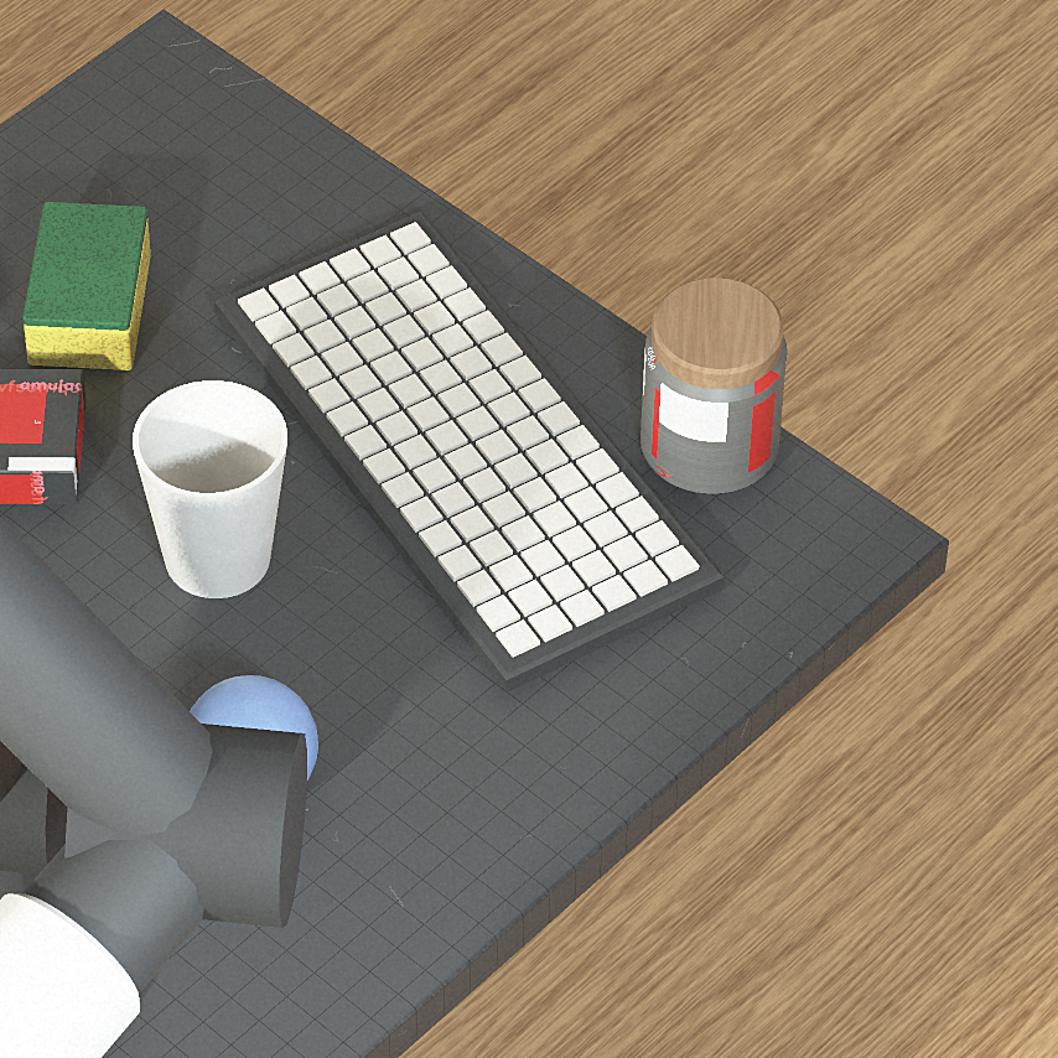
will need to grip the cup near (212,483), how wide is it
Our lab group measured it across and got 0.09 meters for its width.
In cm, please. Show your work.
Real size = 9.0 cm (your figure)
Answer: 9.0 cm
